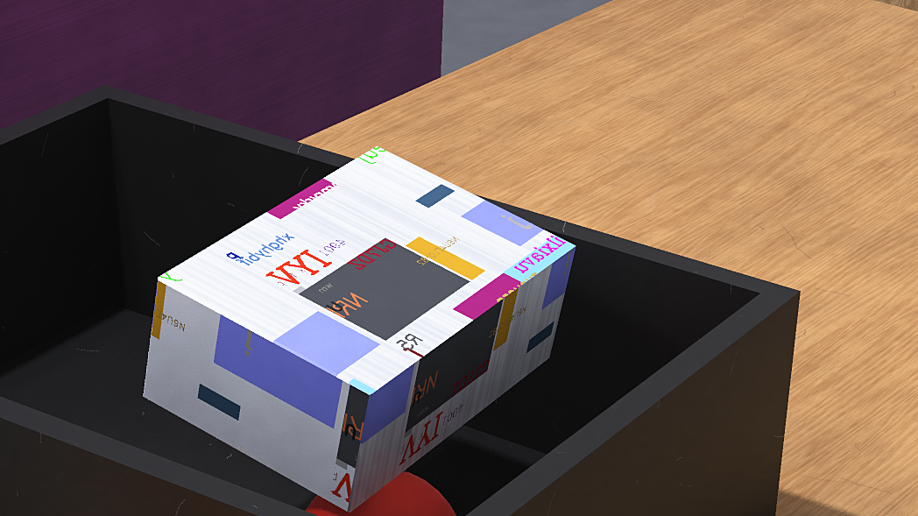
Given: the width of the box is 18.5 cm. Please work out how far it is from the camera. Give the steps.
Actual size ≈ 18.5 cm (given)
Edges: (218, 241), (496, 398)
Apparent size = √((496 − 218)² + (398 − 241)²) = 319 px
Focal length ≈ 2550 px
Distance = focal length × actual size ÷ apparent size = 2550 × 18.5 ÷ 319 = 147.9 cm
